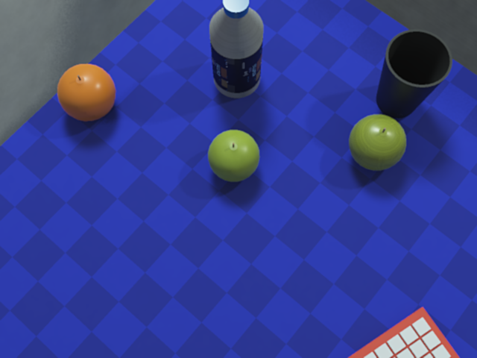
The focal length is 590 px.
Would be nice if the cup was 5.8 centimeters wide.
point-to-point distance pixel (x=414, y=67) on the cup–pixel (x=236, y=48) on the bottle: 25.6 centimeters
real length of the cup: 12.1 centimeters
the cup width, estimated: 7.7 centimeters
